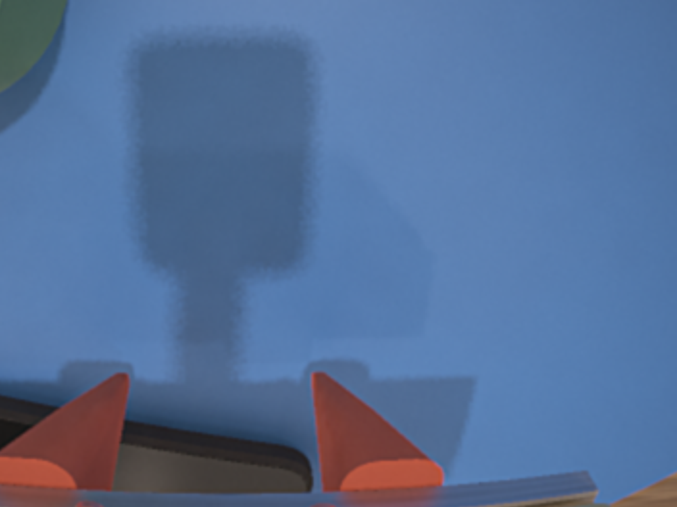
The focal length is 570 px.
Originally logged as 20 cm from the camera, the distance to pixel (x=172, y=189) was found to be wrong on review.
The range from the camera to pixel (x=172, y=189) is 10.9 cm.
